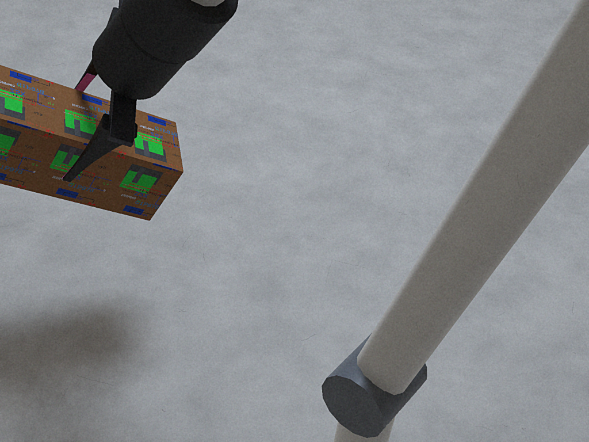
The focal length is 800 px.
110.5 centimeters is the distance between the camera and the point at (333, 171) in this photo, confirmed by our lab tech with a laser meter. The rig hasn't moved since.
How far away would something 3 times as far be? 331.5 centimeters
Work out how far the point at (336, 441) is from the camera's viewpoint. 64.7 centimeters
